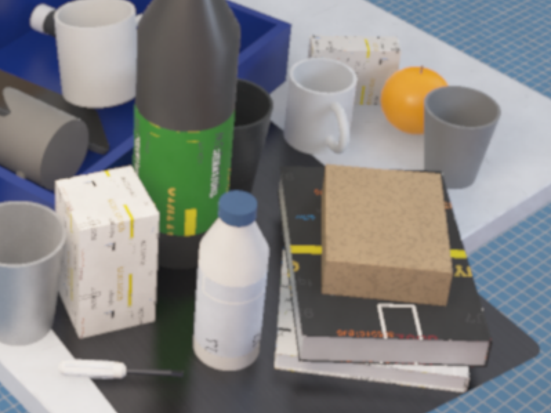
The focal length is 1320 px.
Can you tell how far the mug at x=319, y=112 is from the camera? 52.6 inches.
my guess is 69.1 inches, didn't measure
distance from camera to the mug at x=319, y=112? 52.6 inches.
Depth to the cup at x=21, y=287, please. 42.6 inches.
